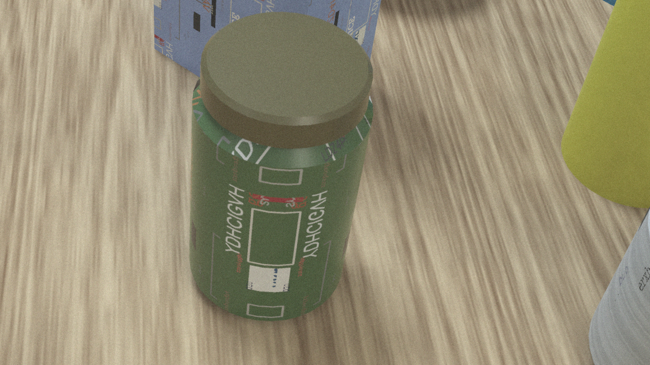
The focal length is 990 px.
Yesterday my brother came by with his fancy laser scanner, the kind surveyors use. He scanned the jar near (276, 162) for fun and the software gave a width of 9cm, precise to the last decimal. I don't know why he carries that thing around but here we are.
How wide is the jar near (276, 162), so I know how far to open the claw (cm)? 9cm
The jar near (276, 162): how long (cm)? ~17.7cm
